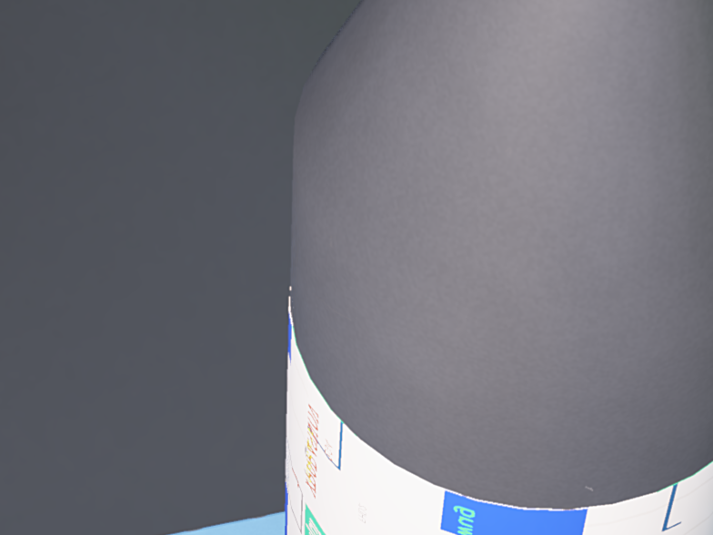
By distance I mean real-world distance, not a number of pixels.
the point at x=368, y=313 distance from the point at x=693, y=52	2 in.
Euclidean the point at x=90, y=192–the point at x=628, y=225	61 in.
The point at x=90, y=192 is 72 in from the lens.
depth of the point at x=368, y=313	12 in.
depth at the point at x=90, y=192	72 in.
